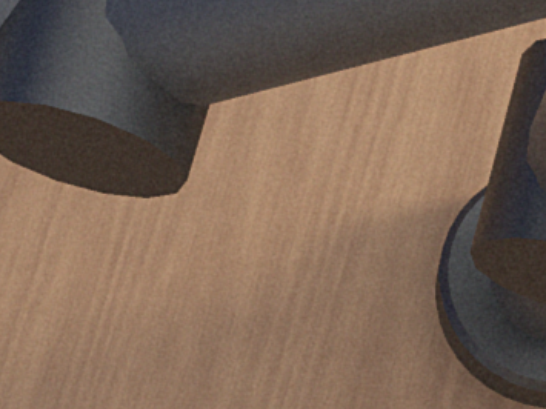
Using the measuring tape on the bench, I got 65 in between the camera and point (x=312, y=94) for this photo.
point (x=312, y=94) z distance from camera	65 in
